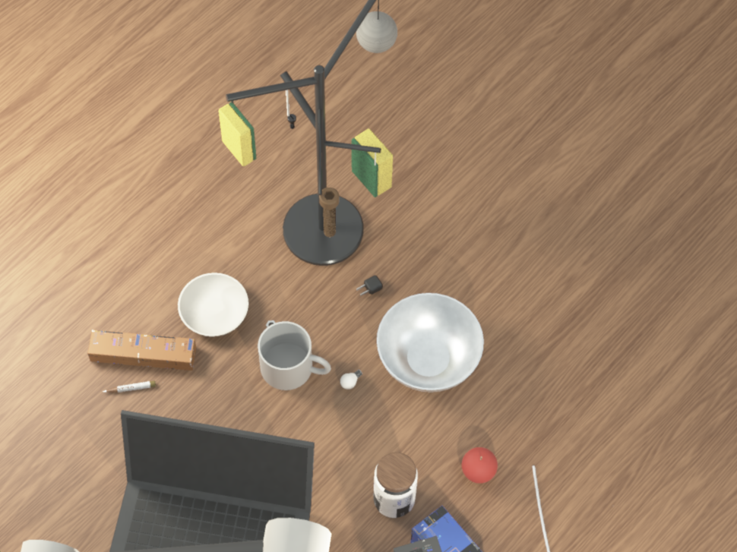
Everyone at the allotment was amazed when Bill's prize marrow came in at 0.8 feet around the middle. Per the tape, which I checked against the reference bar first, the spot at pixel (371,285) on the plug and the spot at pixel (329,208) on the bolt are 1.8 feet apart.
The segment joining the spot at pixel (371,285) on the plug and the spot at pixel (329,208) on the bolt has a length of 1.8 feet.
